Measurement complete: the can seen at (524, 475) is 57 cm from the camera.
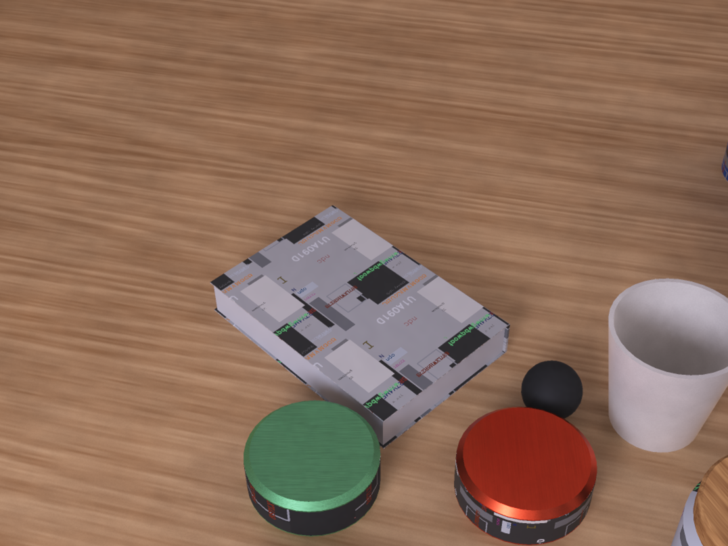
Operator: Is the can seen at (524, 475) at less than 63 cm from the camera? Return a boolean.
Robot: True
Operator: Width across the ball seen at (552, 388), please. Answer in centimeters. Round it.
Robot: 3 cm
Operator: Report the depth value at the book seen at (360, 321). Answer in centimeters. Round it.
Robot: 66 cm
